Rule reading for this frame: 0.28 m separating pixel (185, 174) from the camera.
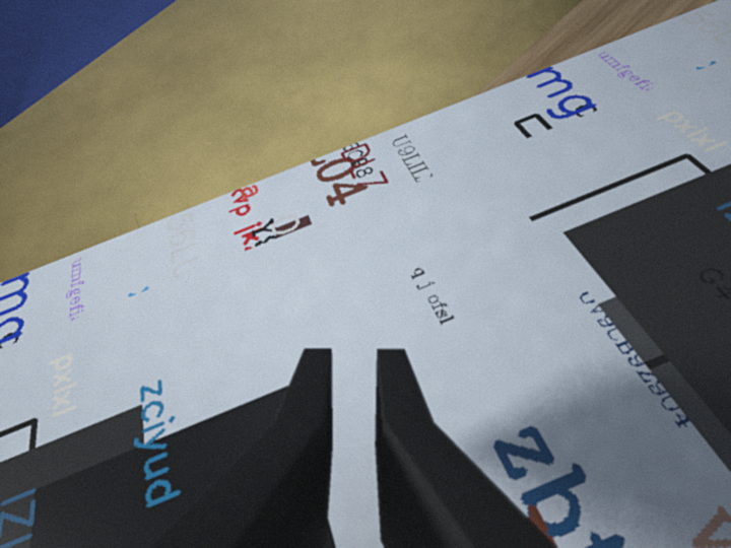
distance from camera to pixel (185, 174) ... 0.28 m
